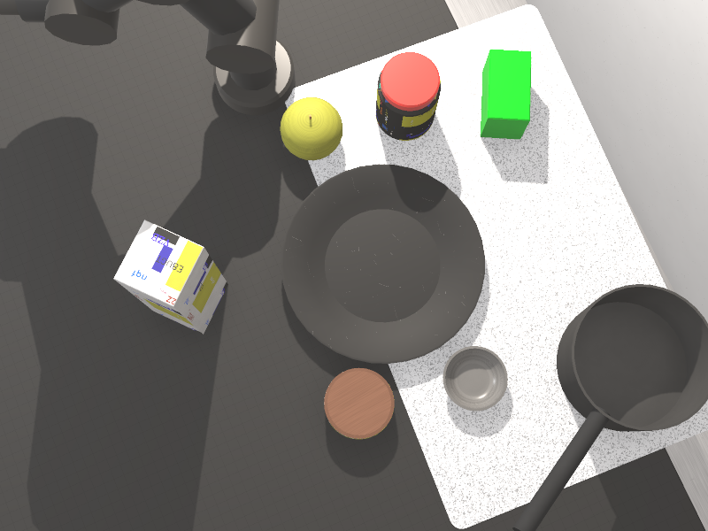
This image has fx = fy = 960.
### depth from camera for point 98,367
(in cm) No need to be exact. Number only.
119

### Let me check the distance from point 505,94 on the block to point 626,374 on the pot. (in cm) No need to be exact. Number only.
38

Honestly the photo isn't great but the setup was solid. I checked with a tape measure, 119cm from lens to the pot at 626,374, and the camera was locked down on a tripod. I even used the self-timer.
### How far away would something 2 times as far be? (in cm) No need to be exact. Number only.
238

